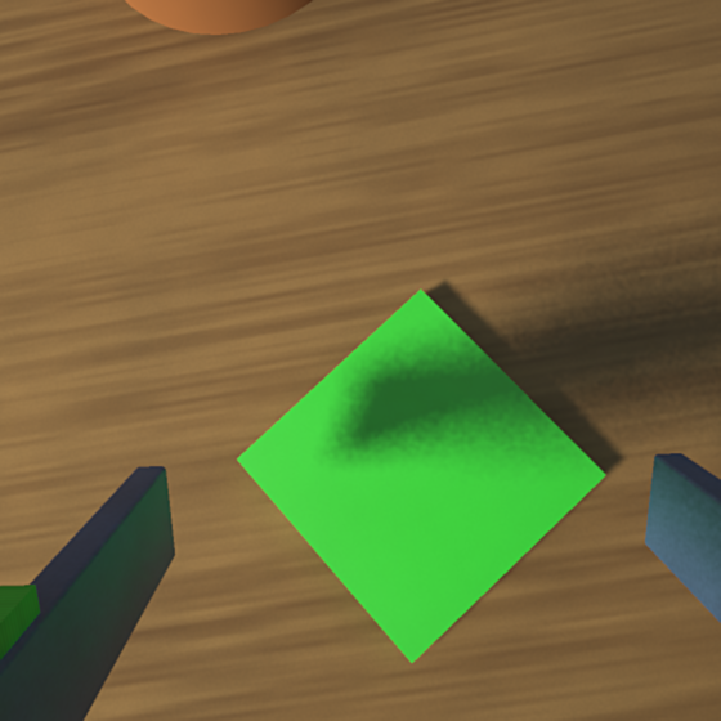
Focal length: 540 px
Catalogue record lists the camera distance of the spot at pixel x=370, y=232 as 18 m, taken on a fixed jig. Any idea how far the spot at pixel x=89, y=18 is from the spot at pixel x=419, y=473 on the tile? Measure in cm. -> Roughly 20.1 cm
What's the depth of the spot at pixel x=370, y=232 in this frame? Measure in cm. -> Roughly 18 cm. The 18 m figure must have the wrong number or unit.
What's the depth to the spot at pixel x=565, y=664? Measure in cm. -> Roughly 15.6 cm
